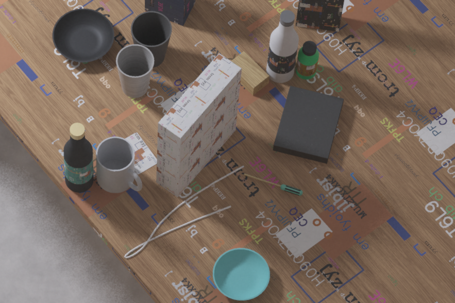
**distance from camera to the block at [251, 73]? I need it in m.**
4.67

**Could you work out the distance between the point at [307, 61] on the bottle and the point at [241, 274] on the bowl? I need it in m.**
0.49

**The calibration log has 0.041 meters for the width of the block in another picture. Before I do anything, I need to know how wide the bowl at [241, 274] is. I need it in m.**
0.12

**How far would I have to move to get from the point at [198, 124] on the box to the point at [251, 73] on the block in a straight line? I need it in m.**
0.33

